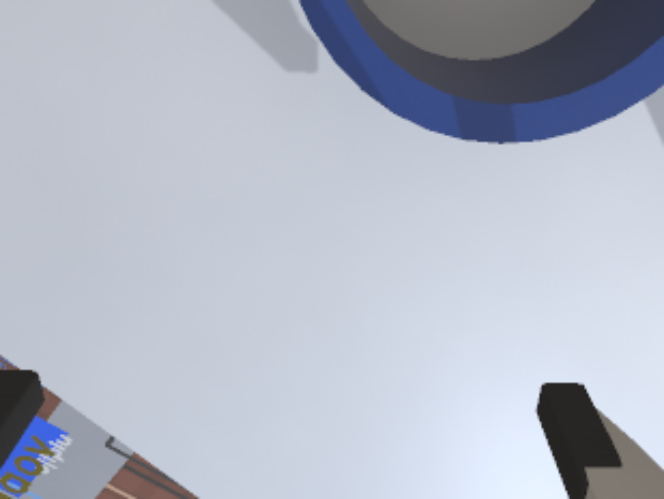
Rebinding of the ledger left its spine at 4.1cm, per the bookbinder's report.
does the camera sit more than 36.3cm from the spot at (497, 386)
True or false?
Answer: False
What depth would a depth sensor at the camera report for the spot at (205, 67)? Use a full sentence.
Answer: The distance from the camera to the spot at (205, 67) is 18.4cm.
